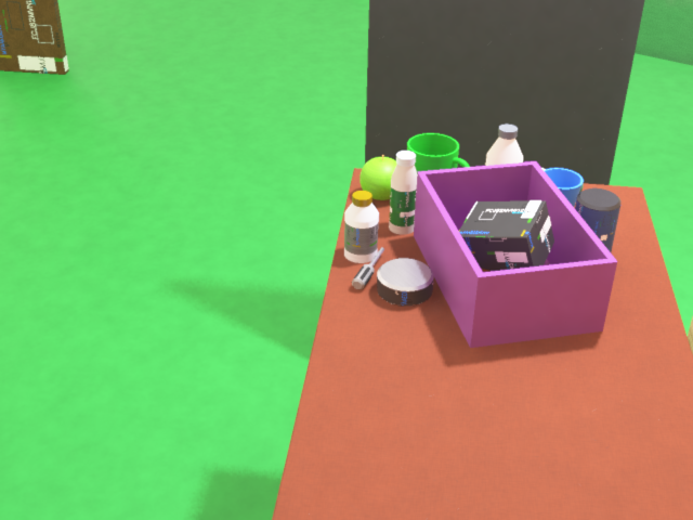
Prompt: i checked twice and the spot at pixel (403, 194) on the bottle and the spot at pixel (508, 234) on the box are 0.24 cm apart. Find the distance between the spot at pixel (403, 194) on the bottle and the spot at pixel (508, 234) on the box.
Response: It looks closer to 0.245m, so I'd double-check that 0.24 cm.

